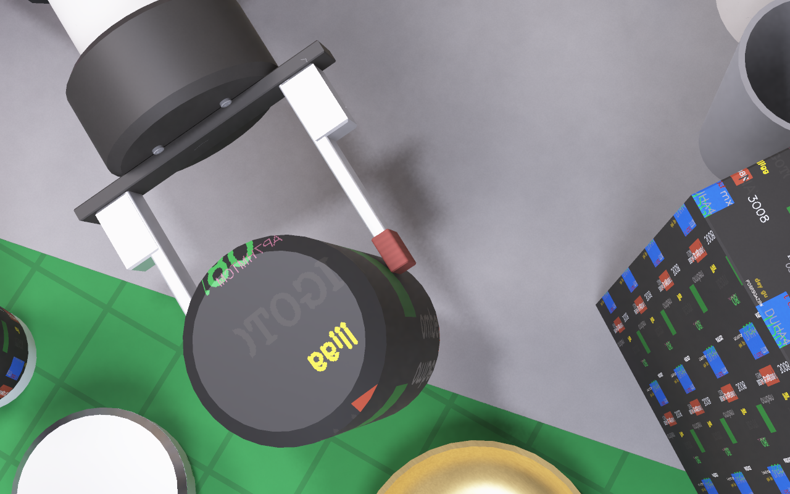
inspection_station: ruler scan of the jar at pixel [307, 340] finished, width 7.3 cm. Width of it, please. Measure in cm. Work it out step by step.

Real size = 7.3 cm (as stated)
There's nothing to calculate: the width is 7.3 cm.
